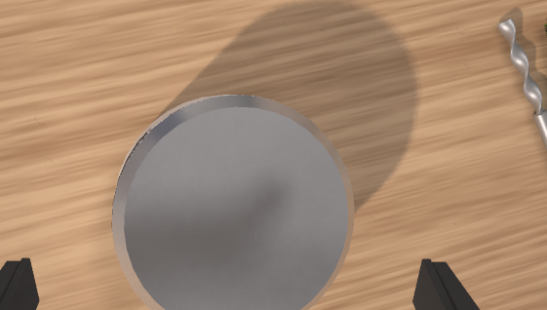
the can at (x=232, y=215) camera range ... 18cm
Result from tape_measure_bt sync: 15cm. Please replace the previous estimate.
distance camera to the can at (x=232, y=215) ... 15cm
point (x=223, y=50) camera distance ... 17cm
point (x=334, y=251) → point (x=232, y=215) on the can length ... 3cm
